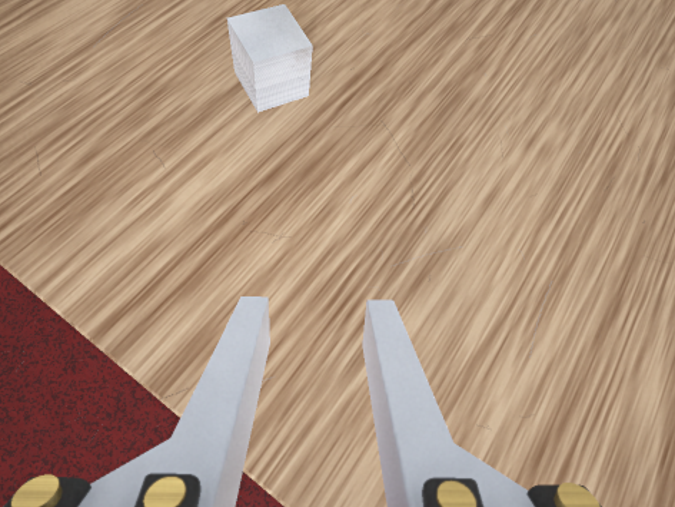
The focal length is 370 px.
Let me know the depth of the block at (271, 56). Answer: 24.4 centimeters.
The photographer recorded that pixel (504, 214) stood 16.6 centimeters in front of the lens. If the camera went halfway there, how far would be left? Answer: 8.3 centimeters.
